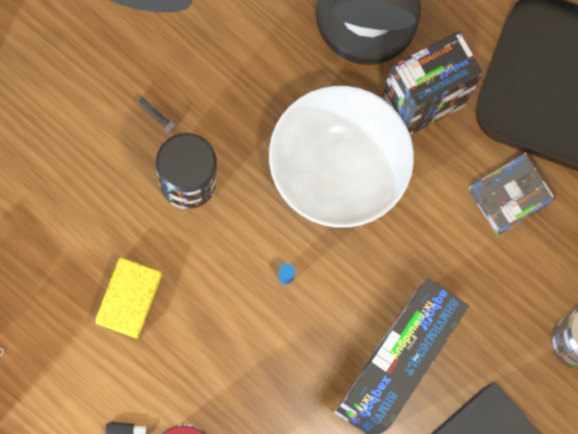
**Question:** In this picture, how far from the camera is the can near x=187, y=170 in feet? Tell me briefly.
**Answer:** That's 6.3 ft.

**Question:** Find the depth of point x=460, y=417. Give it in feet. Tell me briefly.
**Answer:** It's 6.2 ft away.

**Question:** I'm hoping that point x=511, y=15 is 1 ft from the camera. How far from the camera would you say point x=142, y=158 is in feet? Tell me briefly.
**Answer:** Its depth is about 6.6 ft.

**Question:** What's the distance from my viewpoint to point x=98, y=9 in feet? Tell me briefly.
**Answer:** Looks like 6.8 ft.

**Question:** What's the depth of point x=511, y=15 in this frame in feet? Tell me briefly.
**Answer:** About 6.8 ft from the camera.

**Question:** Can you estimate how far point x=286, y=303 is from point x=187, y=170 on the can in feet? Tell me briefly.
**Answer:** That's roughly 0.7 ft.

